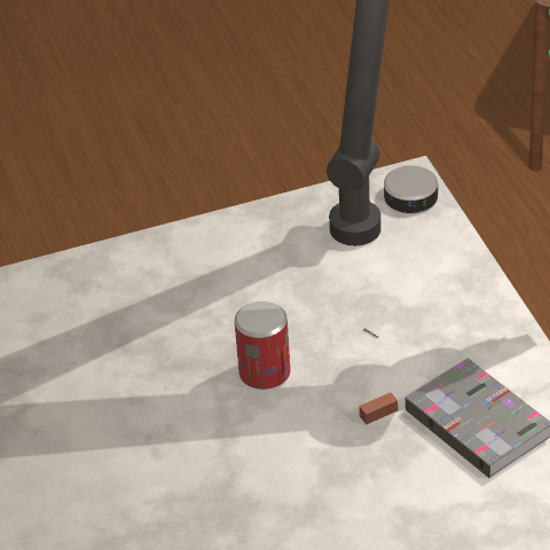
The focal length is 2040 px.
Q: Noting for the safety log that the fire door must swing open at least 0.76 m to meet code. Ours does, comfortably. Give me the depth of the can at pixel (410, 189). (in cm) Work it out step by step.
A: Physical size: about 8.2 cm
Opposite edges: (384, 189), (437, 189)
Apparent size = 437 - 384 = 53 px
Distance from the camera = focal length * physical size / apparent size = 2040 * 8.2 / 53 = 315.6 cm
